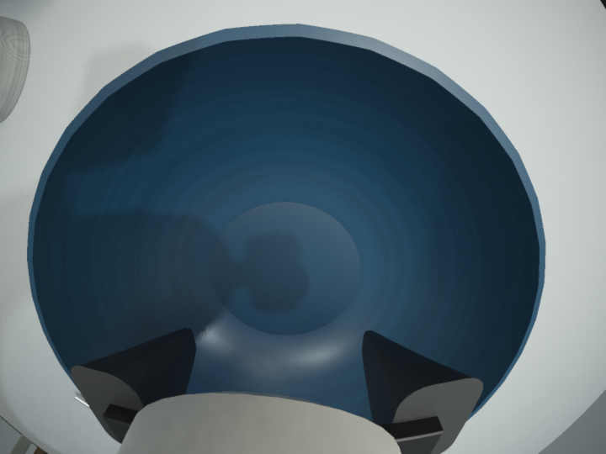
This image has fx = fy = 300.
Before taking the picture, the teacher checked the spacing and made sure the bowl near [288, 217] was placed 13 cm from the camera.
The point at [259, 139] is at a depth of 10.4 cm.
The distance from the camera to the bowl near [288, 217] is 13 cm.
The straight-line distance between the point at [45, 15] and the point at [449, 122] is 21.2 cm.
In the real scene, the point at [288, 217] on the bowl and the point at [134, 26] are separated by 12.1 cm, point to point.
